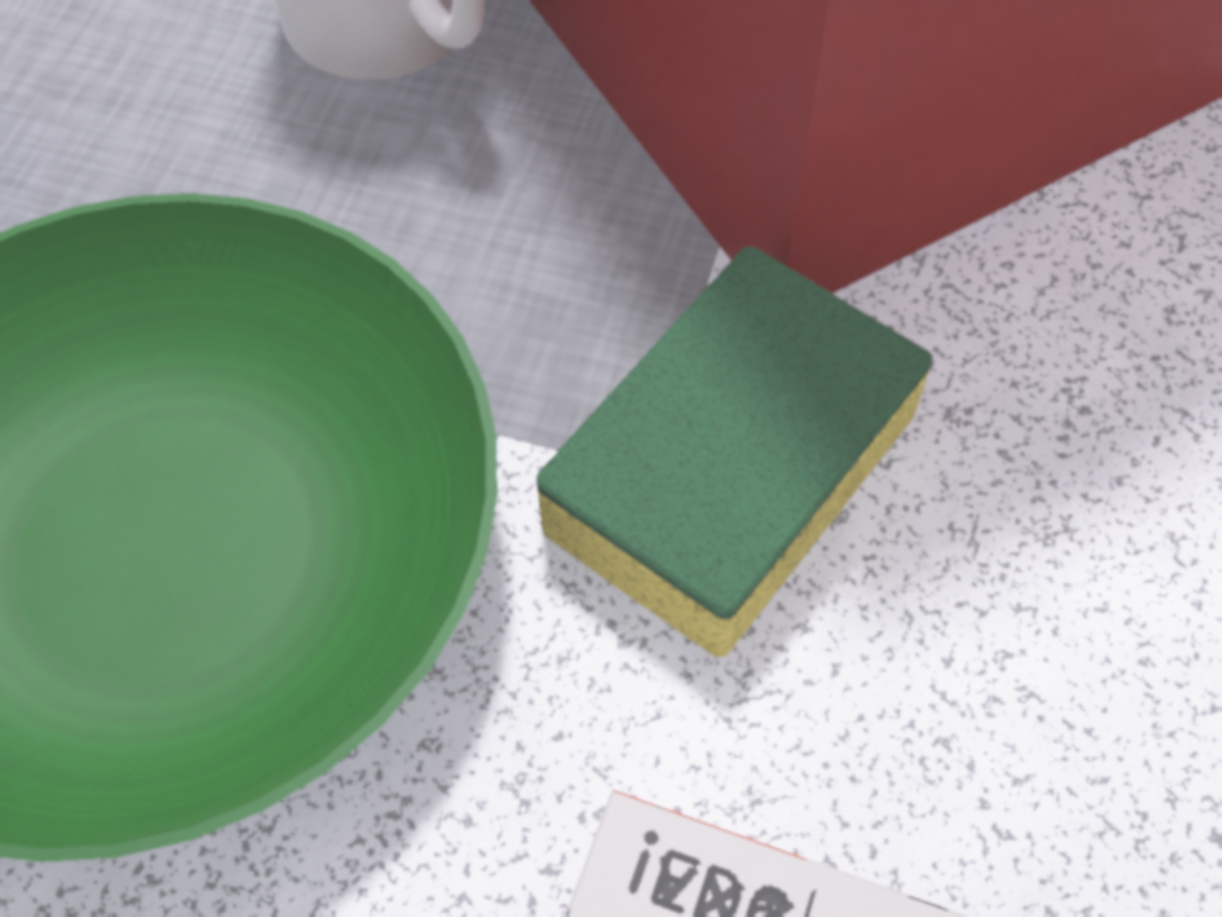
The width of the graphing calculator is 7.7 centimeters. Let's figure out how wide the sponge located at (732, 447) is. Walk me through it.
Depth ≈ 39.1 cm
Endpoints: (636, 365), (832, 518)
Apparent span = √((832 - 636)² + (518 - 365)²) = 249 px
Focal length ≈ 1440 px
Real span = depth · apparent span / focal length = 39.1 · 249 / 1440 = 6.8 cm
